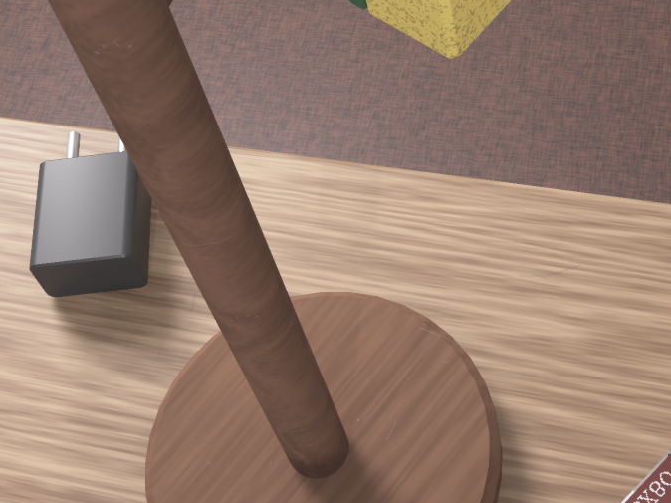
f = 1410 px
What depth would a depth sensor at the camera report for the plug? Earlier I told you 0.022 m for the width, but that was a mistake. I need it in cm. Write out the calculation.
True size ~ 3.9 cm
Edge pixels: (34, 212), (151, 218)
Size in pixels = sqrt((151 - 34)**2 + (218 - 212)**2) = 117 px
Distance from the camera = focal length * true size / size in pixels = 1410 * 3.9 / 117 = 47.0 cm
